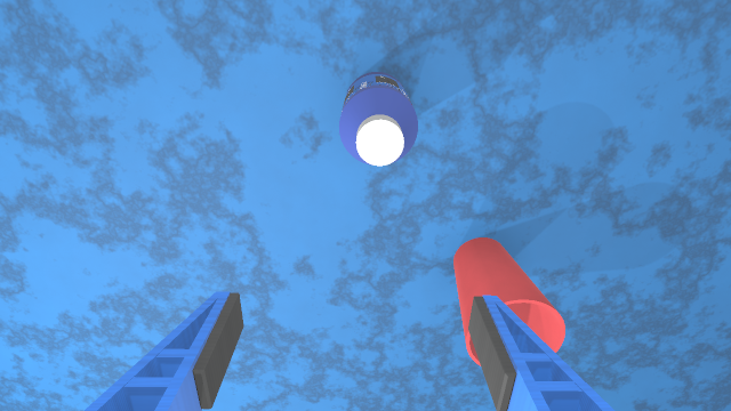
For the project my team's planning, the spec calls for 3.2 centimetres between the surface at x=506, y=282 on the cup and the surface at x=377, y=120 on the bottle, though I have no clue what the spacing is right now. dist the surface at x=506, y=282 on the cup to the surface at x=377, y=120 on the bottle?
18.1 centimetres
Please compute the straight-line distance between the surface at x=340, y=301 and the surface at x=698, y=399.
49.2 centimetres
